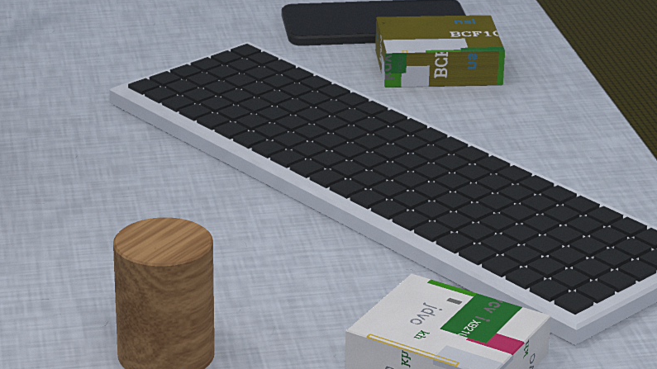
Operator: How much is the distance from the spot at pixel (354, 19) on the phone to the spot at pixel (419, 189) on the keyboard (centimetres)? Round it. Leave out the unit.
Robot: 30
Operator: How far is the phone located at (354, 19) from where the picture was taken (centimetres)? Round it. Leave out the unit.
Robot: 154
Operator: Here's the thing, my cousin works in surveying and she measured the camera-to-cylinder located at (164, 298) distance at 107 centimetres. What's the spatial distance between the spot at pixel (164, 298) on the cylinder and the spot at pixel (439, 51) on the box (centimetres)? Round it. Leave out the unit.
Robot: 43
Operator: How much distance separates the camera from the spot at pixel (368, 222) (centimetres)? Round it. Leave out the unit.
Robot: 124
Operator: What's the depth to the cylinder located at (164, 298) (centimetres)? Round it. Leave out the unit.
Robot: 107
